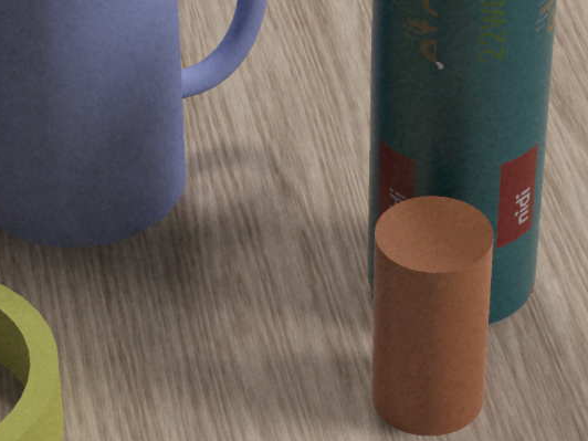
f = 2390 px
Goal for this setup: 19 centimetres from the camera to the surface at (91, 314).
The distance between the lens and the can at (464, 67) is 67 centimetres.
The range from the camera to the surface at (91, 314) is 75 centimetres.
